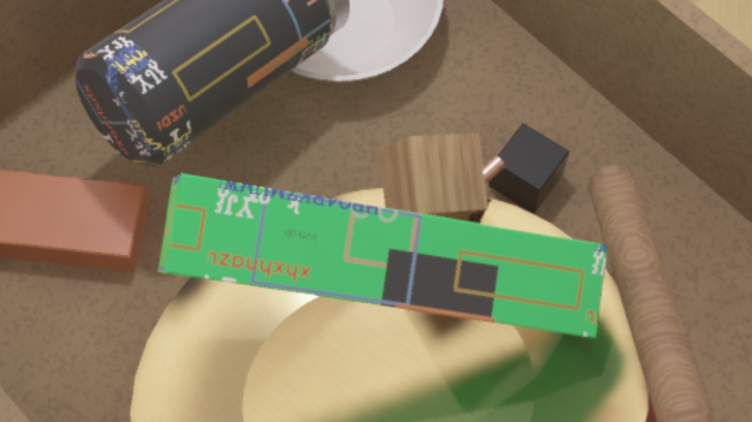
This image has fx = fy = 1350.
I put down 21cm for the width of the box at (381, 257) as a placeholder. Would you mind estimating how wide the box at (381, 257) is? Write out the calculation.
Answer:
Distance: about 61.2 cm
Edge pixels: (376, 303), (391, 210)
Apparent size = sqrt((391 - 376)^2 + (303 - 210)^2) = 94 px
True size = distance * apparent size / focal length = 61.2 * 94 / 1350 = 4.3 cm
